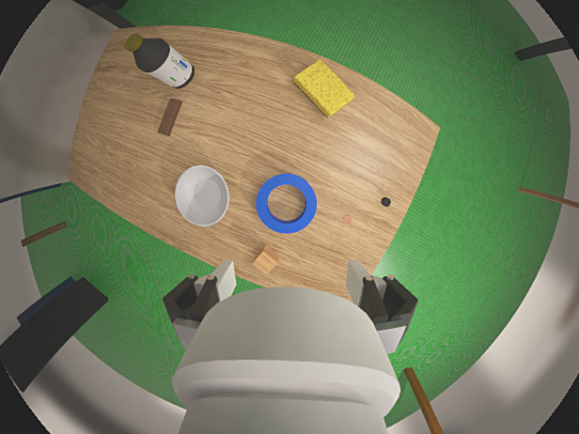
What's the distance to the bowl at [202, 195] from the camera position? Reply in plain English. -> Approximately 0.398 m.
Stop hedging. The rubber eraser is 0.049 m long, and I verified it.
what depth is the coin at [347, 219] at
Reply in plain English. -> Looks like 0.41 m.
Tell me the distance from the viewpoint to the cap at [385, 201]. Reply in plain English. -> 0.389 m, roughly.
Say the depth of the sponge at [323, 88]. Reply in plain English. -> I'd say 0.313 m.
